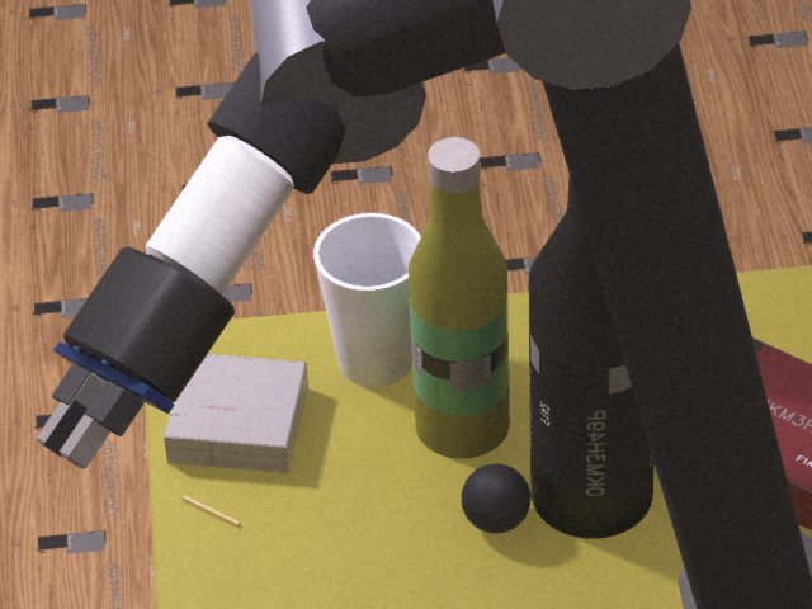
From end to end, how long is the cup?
Approximately 11 cm.

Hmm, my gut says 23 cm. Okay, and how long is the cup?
Approximately 11 cm.

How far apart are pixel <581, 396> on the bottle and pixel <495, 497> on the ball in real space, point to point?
Approximately 10 cm.

